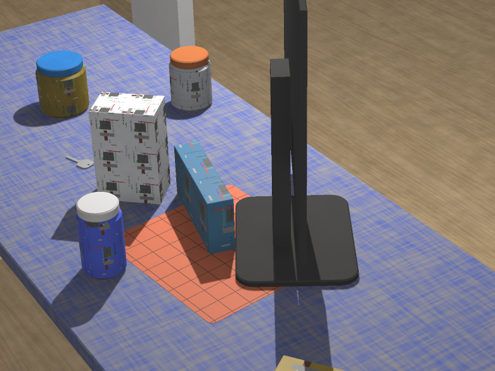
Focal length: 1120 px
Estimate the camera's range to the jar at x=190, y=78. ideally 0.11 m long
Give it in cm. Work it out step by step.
Physical size ≈ 11.4 cm
Edges: (188, 46), (191, 110)
Size in the image = sqrt((191 - 188)^2 + (110 - 46)^2) = 64 px
Distance from the camera = focal length * physical size / size in the image = 1120 * 11.4 / 64 = 199.5 cm
